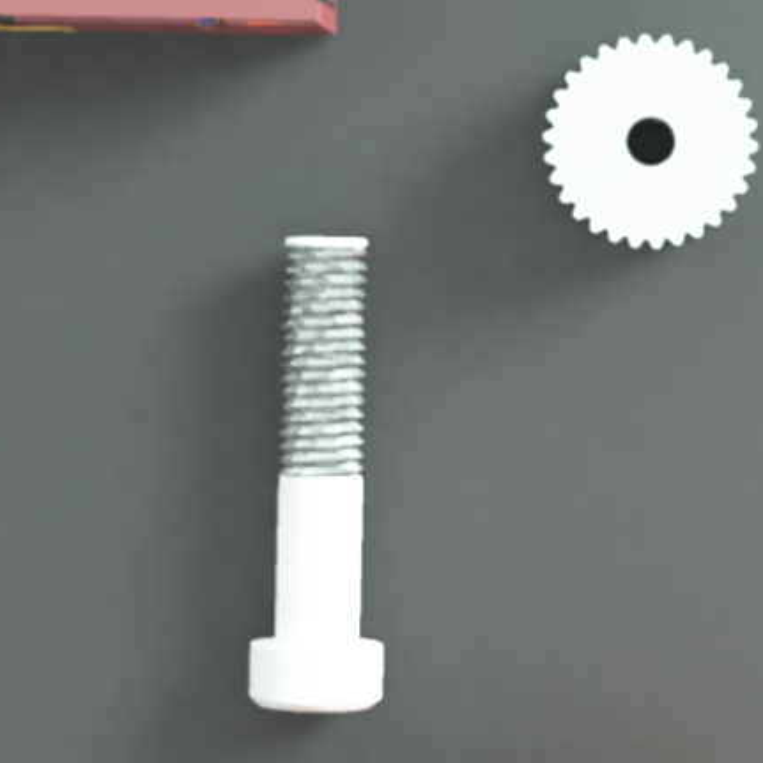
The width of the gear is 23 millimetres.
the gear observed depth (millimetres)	443
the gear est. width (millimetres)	23
